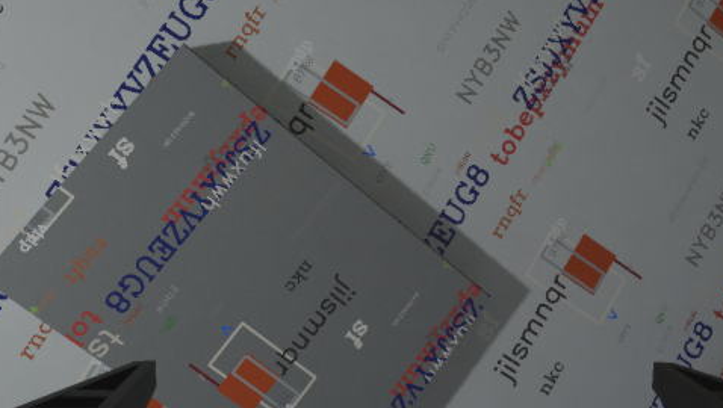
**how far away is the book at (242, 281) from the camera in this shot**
31.8 cm

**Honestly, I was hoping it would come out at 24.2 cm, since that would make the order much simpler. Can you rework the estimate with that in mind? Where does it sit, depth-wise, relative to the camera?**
31.8 cm

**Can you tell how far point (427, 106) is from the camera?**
35.1 cm

